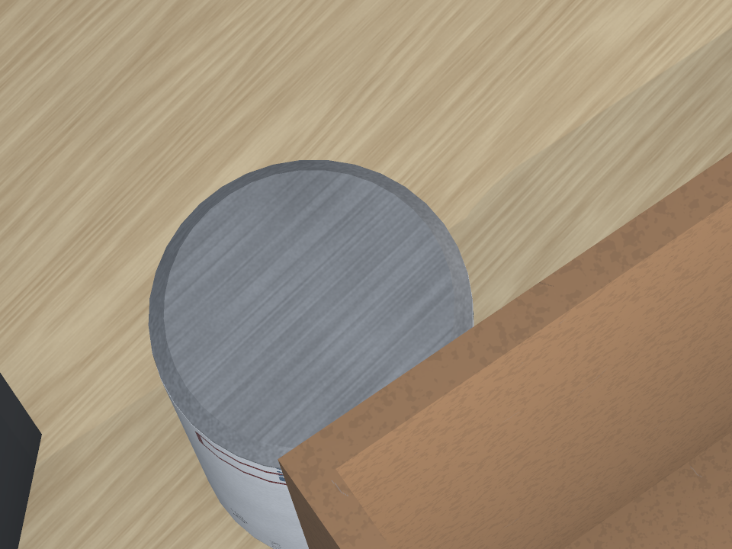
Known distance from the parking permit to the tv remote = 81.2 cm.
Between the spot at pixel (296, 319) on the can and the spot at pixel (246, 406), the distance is 2.3 cm.
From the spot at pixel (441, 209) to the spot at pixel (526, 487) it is 14.6 cm.
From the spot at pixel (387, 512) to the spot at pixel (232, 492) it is 12.2 cm.
